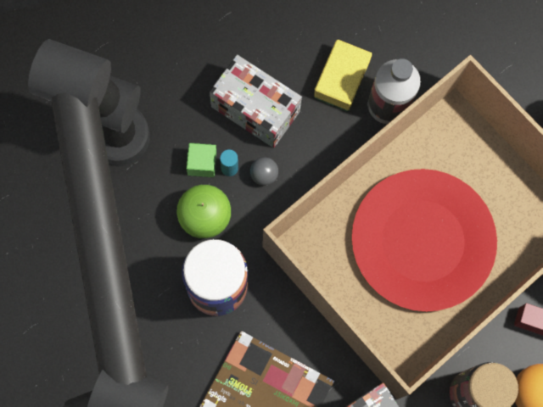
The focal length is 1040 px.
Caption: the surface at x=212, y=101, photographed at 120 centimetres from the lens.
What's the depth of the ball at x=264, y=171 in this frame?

117.4 centimetres.

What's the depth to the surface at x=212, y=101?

120 centimetres.

